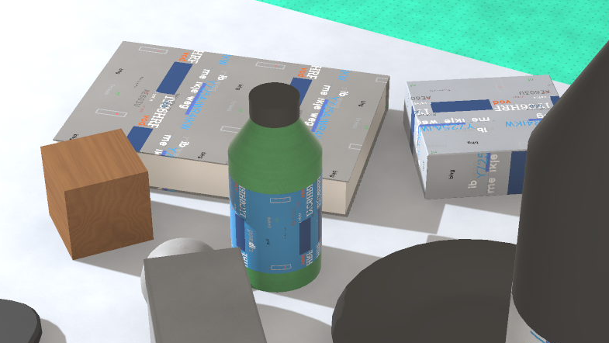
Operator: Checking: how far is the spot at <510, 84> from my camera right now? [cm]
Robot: Roughly 102.5 cm.
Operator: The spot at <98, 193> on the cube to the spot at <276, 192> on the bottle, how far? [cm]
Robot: Estimated: 12.3 cm.
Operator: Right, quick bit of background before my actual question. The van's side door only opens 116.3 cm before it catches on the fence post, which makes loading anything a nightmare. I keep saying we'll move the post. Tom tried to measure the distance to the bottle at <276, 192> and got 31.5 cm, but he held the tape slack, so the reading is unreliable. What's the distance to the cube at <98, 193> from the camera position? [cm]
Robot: Somewhere near 89.8 cm.
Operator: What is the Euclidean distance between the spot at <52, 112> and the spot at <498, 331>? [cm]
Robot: Roughly 39.2 cm in a straight line.
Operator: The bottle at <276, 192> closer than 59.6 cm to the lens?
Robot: no
